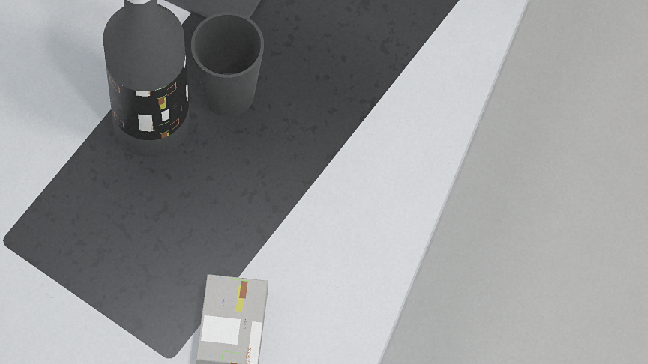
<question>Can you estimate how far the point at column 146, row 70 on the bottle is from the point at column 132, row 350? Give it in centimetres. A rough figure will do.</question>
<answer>Straight line: 28 centimetres.</answer>
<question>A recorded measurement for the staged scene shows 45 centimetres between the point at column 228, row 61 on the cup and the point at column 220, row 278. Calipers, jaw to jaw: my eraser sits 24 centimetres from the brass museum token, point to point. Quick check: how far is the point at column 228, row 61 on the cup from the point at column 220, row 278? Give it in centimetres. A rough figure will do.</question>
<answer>I get 45 centimetres.</answer>
